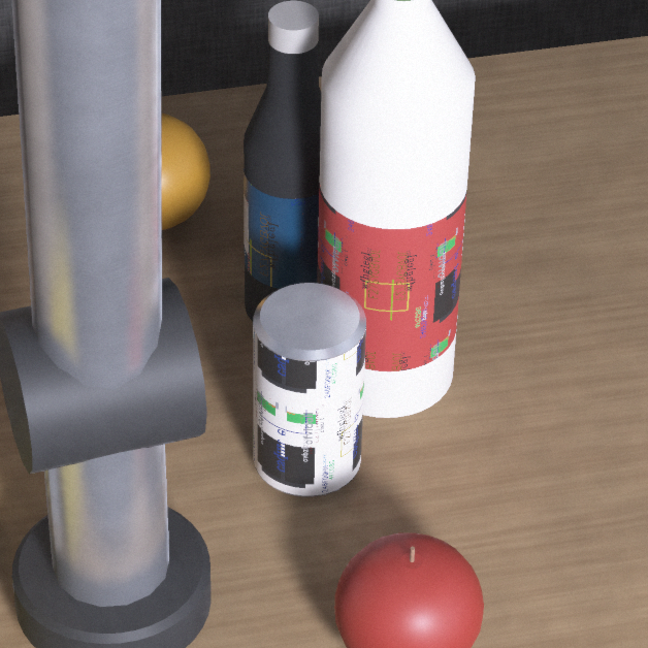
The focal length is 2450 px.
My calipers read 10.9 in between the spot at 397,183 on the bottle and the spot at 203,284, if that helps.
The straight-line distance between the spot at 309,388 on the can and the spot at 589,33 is 30.8 in.
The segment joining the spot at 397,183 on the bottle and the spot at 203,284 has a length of 10.9 in.
